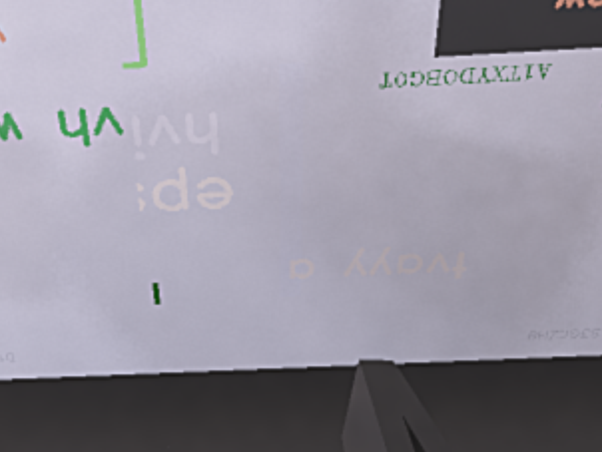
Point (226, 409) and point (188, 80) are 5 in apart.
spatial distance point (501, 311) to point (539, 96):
3 in.
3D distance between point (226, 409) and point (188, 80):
5 in.
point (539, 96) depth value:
9 in.
